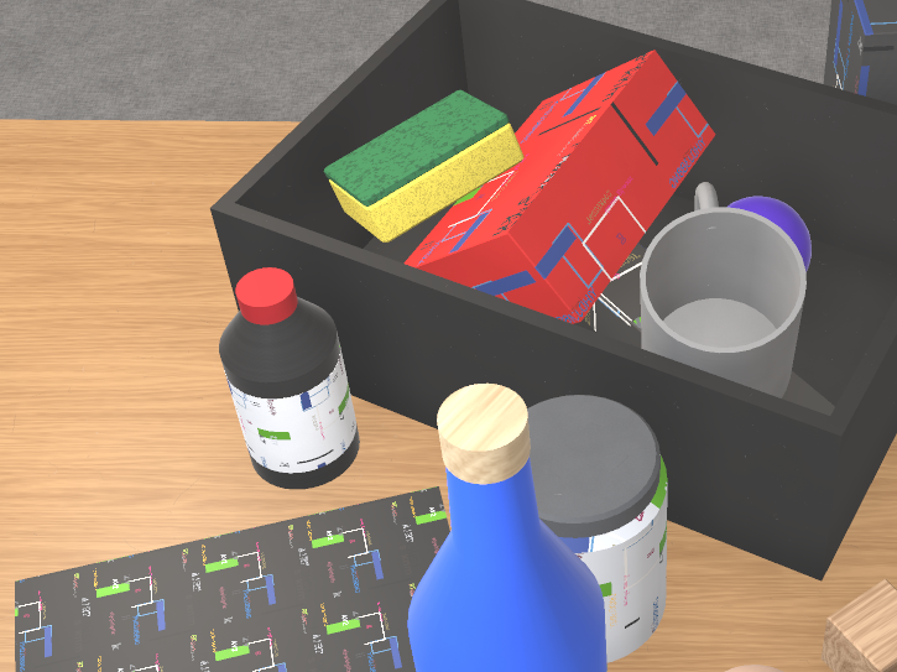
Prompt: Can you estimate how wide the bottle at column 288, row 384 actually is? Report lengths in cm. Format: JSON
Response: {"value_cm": 6.1}

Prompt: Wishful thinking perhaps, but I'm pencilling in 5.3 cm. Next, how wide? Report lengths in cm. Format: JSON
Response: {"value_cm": 6.1}

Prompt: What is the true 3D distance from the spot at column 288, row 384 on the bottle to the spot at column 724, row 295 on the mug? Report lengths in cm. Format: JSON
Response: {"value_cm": 24.9}

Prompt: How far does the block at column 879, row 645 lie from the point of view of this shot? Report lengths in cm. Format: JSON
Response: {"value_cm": 74.4}

